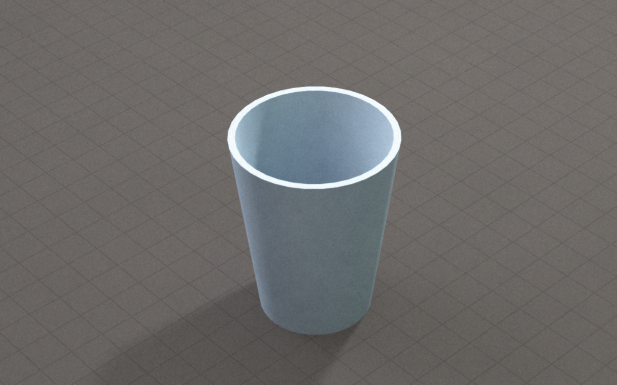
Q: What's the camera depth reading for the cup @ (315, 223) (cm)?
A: 61.6 cm
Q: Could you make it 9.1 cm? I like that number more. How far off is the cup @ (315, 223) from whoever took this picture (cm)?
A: 61.6 cm
